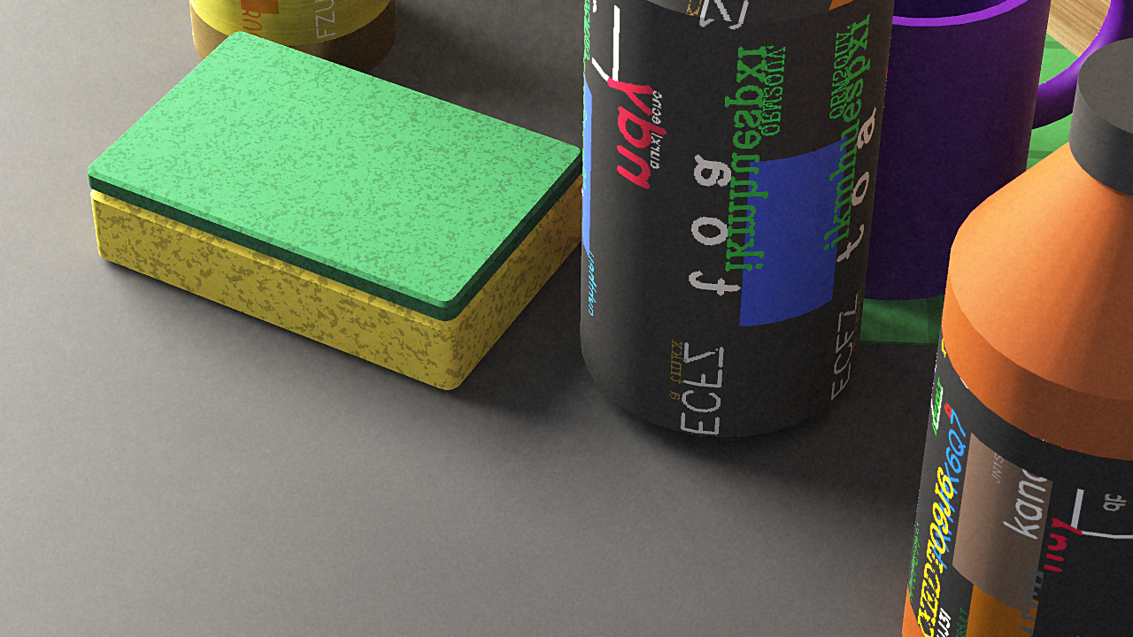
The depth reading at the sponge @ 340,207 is 25 inches.
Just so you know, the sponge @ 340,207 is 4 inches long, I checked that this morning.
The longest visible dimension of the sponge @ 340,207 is 4 inches.
